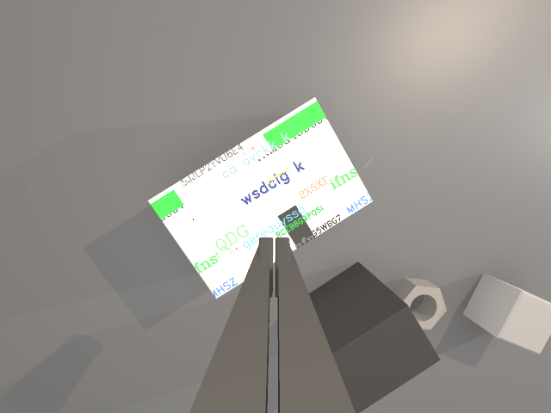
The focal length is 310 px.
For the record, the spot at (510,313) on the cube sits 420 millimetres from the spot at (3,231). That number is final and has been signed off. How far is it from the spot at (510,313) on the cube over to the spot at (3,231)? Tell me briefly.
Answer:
It's 420 millimetres, as stated.
